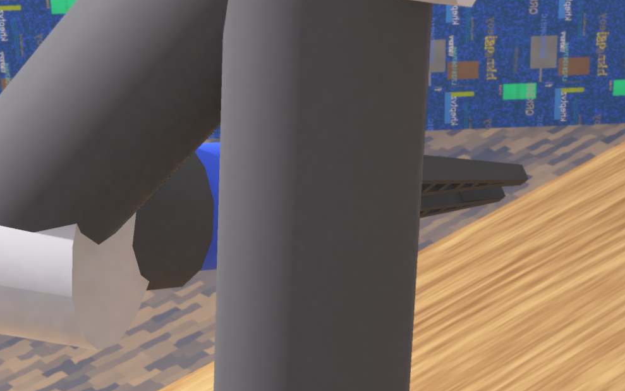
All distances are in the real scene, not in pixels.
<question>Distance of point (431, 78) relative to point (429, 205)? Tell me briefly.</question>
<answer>The distance is about 257.4 cm.</answer>
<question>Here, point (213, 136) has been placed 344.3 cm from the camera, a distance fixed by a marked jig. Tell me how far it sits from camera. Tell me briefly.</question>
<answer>344.3 cm.</answer>
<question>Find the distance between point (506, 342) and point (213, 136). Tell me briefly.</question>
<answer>222 cm</answer>
